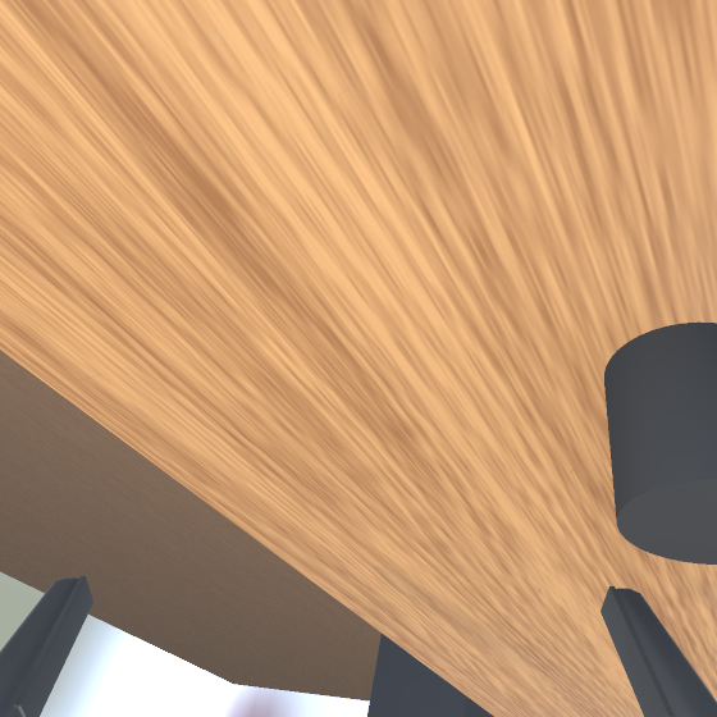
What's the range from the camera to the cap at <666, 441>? 8.1 centimetres
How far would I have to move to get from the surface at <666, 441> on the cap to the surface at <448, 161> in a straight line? 5 centimetres
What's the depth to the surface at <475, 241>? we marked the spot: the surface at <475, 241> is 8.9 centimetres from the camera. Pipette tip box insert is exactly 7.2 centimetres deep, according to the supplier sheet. 8.9 centimetres
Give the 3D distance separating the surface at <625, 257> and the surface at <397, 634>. 22.2 centimetres
